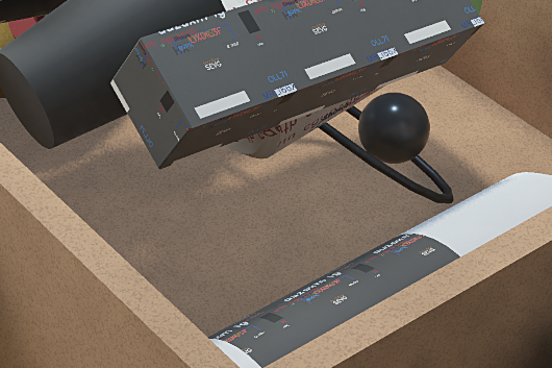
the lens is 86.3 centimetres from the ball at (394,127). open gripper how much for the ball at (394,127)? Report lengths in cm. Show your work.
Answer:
Depth = 86.3 cm, as given
Endpoints: (358, 128), (429, 128)
Size in the image = 429 - 358 = 71 px
Focal length ~ 1560 px
True size = depth * size in the image / focal length = 86.3 * 71 / 1560 = 3.9 cm
